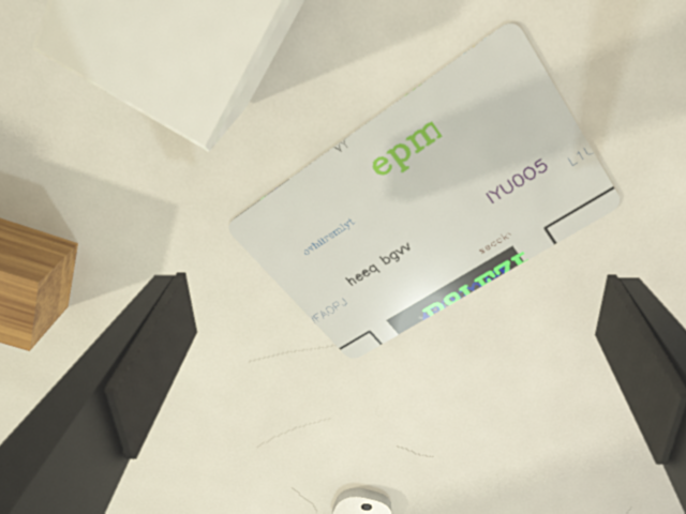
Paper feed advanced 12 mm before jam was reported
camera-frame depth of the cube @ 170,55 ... 105 mm.
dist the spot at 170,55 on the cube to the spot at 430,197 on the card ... 70 mm.
